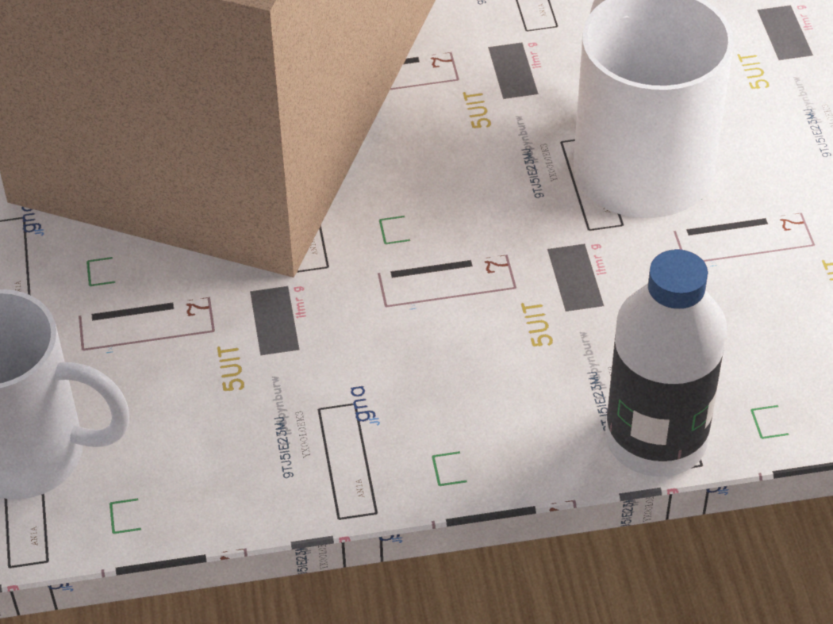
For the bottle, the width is 57 millimeters.
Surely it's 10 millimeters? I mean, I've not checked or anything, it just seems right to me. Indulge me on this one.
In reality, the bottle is 57 millimeters wide.
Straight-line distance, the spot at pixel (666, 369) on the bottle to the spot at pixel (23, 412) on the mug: 346 millimeters.
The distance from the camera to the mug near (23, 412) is 1096 millimeters.
